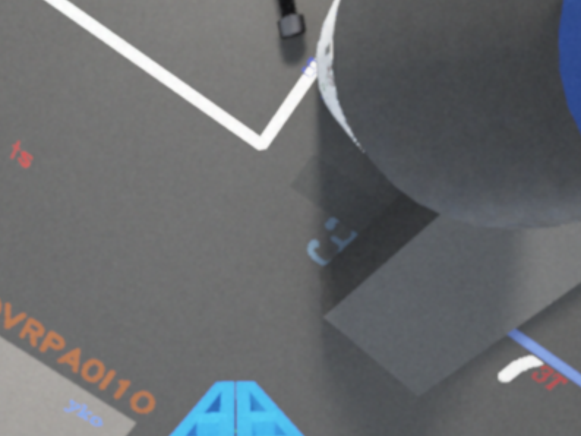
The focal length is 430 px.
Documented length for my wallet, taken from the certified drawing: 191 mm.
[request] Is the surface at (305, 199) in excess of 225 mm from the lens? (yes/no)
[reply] no
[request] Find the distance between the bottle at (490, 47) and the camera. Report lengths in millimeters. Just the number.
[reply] 41
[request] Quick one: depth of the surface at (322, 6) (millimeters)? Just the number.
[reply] 152
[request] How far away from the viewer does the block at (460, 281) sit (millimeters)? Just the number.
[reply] 143
